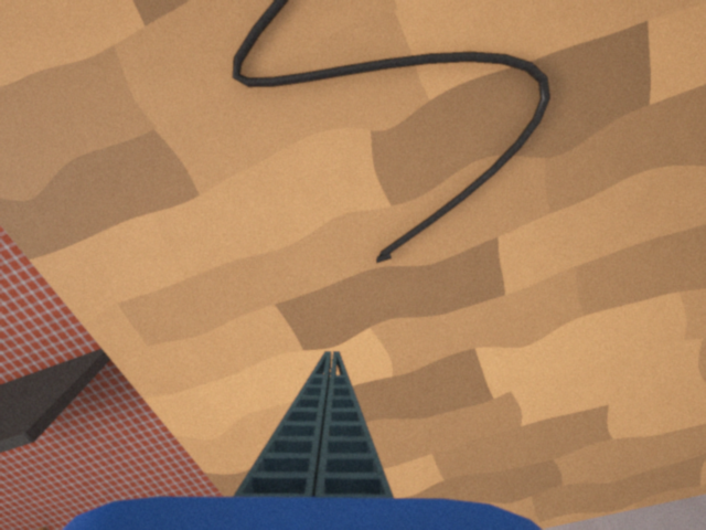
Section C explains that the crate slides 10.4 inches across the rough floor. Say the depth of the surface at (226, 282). 10.3 inches
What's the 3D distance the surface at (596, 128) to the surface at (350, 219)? 6 inches
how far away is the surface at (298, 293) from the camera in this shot 10.4 inches
